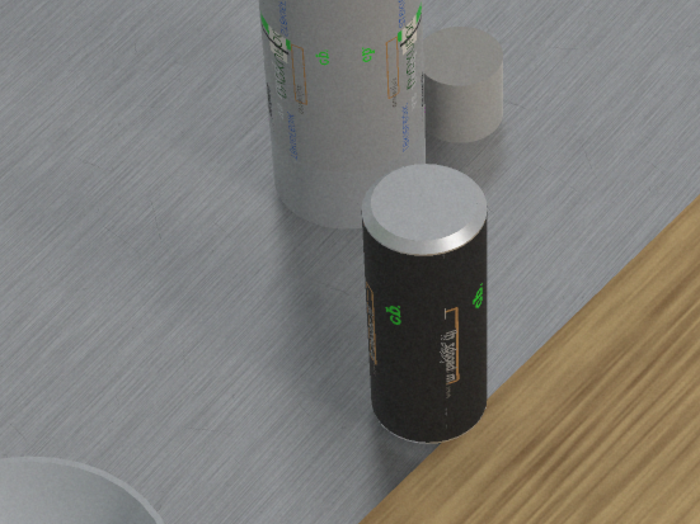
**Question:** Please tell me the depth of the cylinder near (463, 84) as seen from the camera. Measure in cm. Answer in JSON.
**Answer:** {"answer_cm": 128}

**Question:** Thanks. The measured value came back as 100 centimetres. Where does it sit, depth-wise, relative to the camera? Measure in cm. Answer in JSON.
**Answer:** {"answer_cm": 100}

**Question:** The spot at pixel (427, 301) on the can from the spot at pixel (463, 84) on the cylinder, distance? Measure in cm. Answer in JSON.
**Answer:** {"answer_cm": 16.3}

